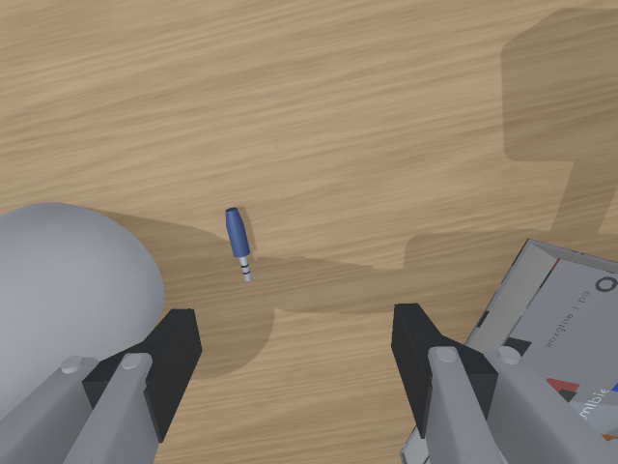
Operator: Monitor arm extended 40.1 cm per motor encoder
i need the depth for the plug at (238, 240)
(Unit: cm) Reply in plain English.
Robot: Roughly 13.6 centimetres.
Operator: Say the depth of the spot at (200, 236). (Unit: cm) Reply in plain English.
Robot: I'd estimate 14.2 centimetres.
